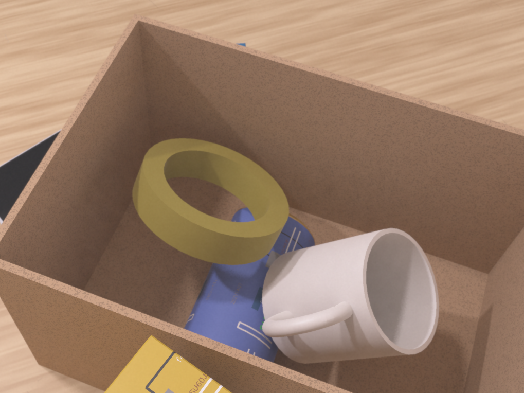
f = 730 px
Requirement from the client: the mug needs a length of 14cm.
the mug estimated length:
11.4cm.
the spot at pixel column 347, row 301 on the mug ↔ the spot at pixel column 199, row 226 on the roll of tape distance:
10cm.
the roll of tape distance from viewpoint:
44.8cm.
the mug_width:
7.6cm.
